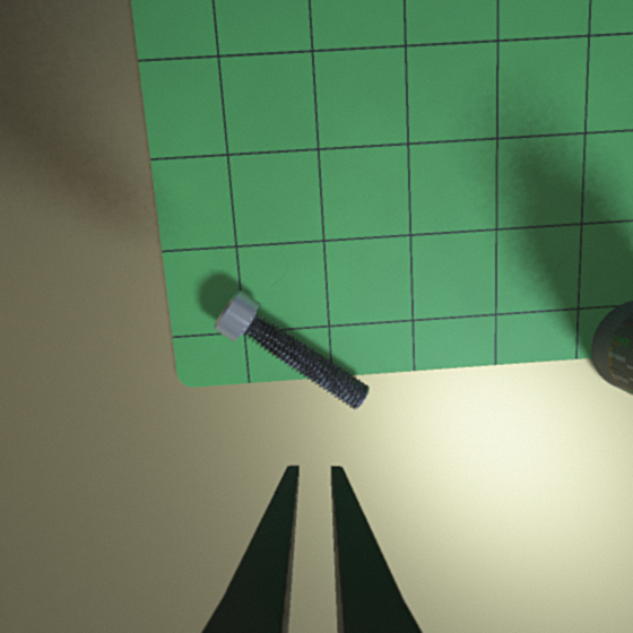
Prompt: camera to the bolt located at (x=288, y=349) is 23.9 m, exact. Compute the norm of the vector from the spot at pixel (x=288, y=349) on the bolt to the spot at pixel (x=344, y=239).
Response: 6.7 cm

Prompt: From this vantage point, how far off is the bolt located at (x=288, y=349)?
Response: 23.9 m can't be right. It looks like about 23.9 cm.

